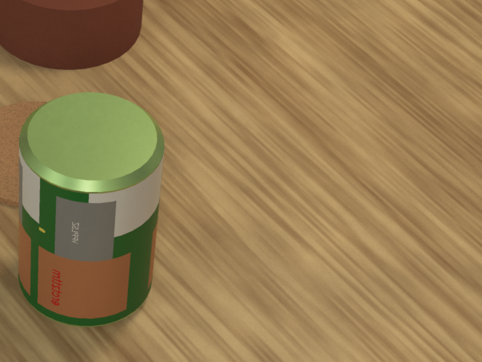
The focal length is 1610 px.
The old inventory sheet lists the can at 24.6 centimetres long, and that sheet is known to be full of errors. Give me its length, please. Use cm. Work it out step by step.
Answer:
Depth ≈ 84.8 cm
Endpoints: (89, 326), (92, 92)
Apparent span = sqrt((92 - 89)^2 + (326 - 92)^2) = 234 px
Actual span = depth * apparent span / focal length = 84.8 * 234 / 1610 = 12.3 cm
